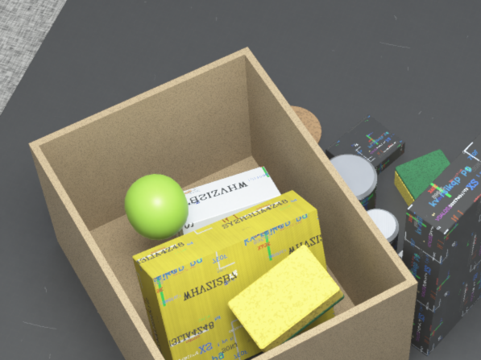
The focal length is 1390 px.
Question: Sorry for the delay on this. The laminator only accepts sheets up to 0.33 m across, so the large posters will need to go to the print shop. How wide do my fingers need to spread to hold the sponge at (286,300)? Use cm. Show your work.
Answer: Distance from the camera ≈ 160.7 cm
Opposite edges: (265, 274), (306, 326)
Size in pixels = √((306 − 265)² + (326 − 274)²) = 66 px
Actual size = distance from the camera × size in pixels / focal length = 160.7 × 66 / 1390 = 7.6 cm
